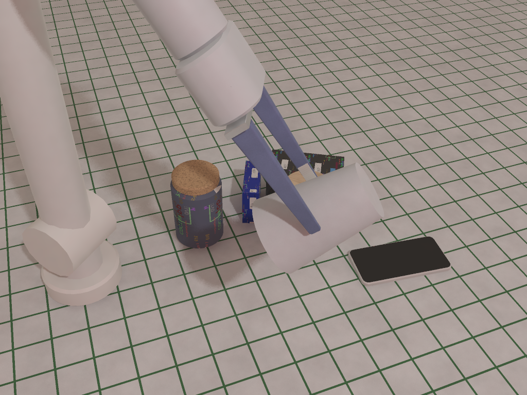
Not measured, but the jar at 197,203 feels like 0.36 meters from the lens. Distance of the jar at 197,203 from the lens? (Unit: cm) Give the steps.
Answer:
Actual size ≈ 7.6 cm
Edges: (172, 205), (222, 202)
Size in pixels = √((222 − 172)² + (205 − 202)²) = 50 px
Focal length ≈ 550 px
Distance from the camera = focal length × actual size ÷ size in pixels = 550 × 7.6 ÷ 50 = 83.6 cm
